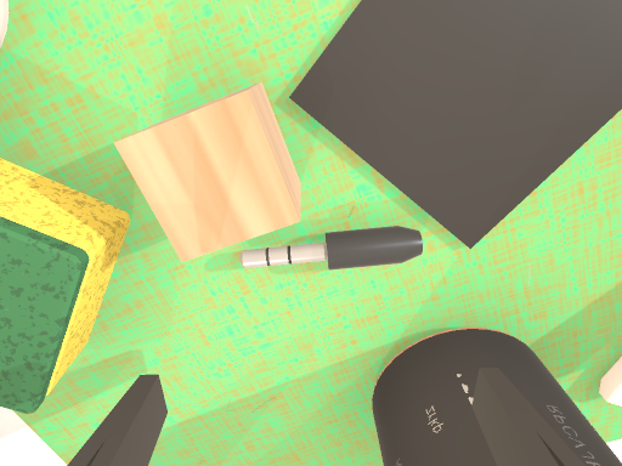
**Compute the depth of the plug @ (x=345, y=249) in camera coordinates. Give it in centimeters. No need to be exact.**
13 centimetres

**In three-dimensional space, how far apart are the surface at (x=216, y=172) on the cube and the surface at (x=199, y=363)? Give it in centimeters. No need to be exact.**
10 centimetres

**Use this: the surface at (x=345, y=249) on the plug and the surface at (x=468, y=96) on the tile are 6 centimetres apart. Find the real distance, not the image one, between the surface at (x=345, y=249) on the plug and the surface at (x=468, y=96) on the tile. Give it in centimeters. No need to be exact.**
6 centimetres

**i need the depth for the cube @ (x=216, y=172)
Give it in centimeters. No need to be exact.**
9 centimetres

